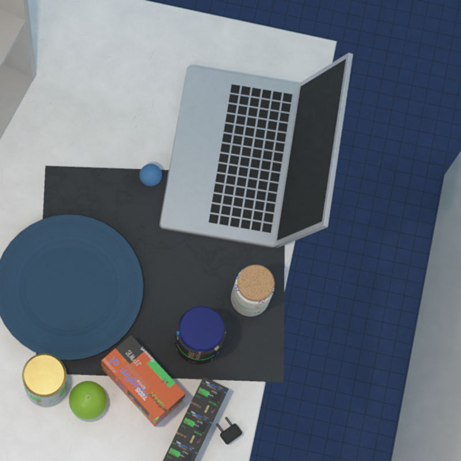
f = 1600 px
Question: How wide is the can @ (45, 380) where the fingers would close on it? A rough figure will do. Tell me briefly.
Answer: roughly 7 centimetres

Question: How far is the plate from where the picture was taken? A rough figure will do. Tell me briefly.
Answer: 281 centimetres.

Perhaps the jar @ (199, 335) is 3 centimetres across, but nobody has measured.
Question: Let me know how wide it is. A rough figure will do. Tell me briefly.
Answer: Something like 8 centimetres.

